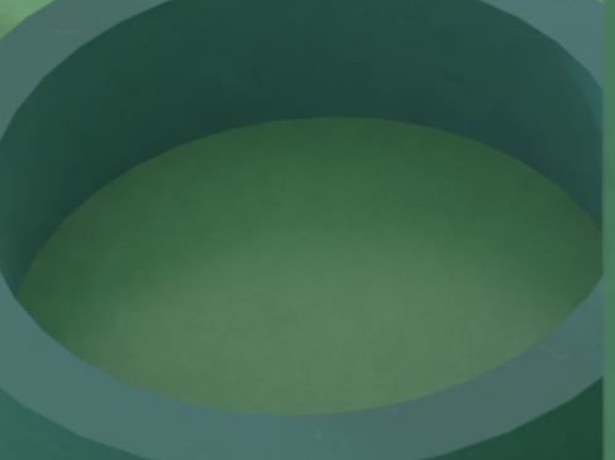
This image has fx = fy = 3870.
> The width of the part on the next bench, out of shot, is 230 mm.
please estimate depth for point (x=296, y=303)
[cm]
approx. 47.3 cm
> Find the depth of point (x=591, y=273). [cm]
approx. 47.4 cm
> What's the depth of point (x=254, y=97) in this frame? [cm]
approx. 49.4 cm
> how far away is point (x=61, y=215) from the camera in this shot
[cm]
approx. 48.5 cm
